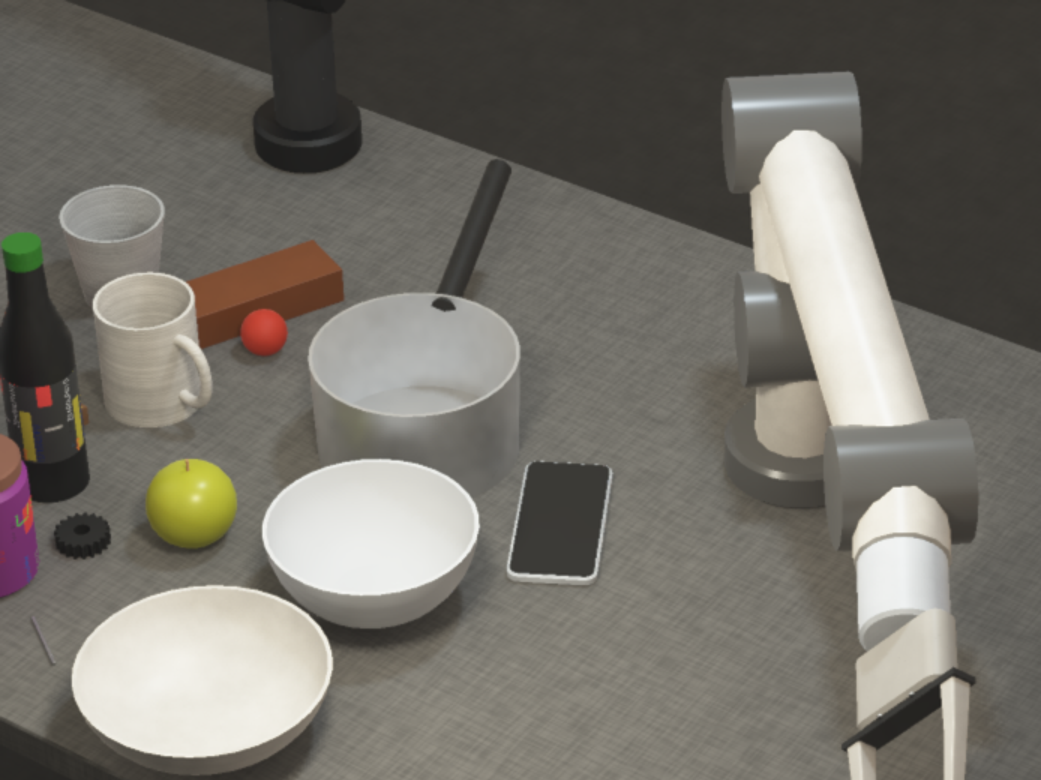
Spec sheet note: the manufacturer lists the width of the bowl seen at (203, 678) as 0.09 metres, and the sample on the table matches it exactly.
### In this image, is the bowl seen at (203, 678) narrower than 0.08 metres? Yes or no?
no

